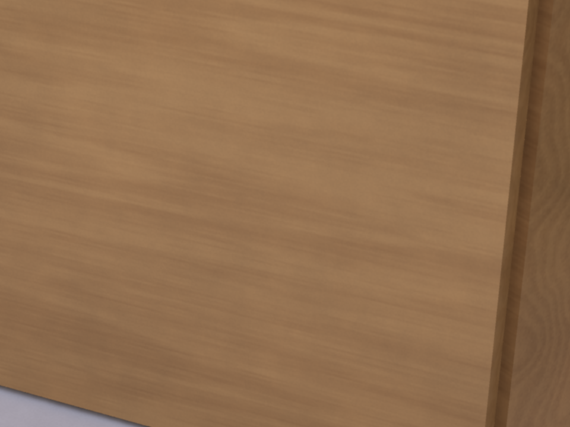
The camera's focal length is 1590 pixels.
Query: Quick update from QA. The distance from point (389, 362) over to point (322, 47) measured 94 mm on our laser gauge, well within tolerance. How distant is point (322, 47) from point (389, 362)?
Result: 94 mm
